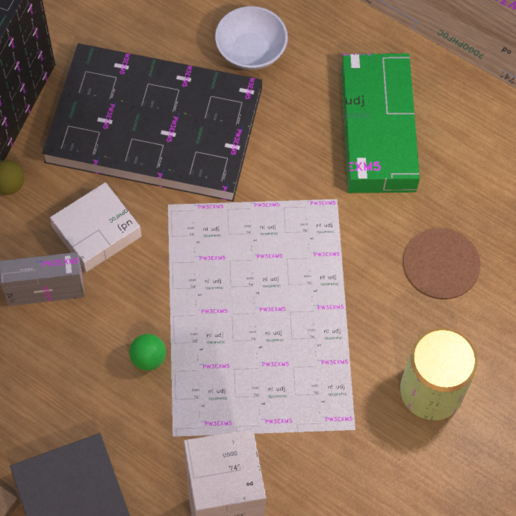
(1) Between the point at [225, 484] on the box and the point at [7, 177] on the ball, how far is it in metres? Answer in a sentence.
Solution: As the crow flies, the point at [7, 177] on the ball to the point at [225, 484] on the box is 0.54 m.
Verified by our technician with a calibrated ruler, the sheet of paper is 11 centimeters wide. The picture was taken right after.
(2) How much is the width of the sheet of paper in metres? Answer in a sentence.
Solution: The physical width of the sheet of paper comes out to 0.11 m.
